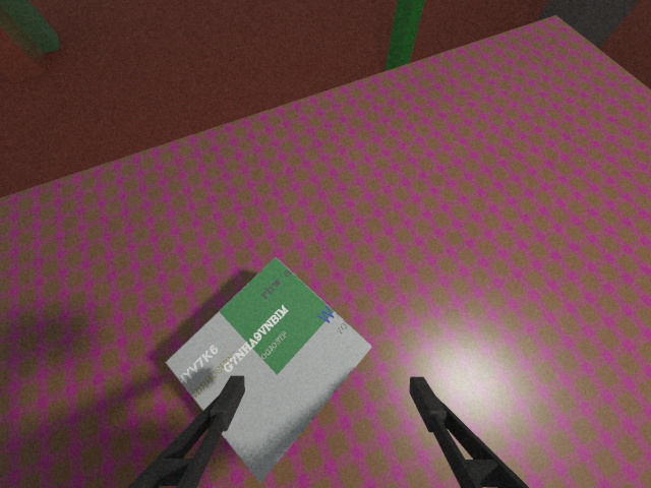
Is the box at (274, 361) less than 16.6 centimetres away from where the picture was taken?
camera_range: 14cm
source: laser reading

yes

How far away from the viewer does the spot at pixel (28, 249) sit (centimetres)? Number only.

22.5

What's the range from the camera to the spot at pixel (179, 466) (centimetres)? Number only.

6.9

